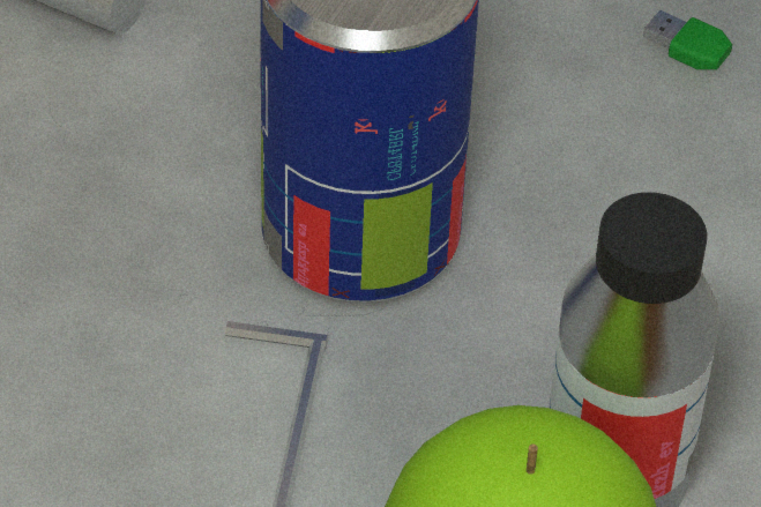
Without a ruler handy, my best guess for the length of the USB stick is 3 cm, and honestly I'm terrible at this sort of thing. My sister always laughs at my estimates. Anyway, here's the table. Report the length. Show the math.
Distance from the camera ≈ 90.7 cm
Opposite edges: (649, 22), (726, 57)
Size in pixels = √((726 − 649)² + (57 − 22)²) = 85 px
Focal length ≈ 2520 px
True size = distance from the camera × size in pixels / focal length = 90.7 × 85 / 2520 = 3.1 cm
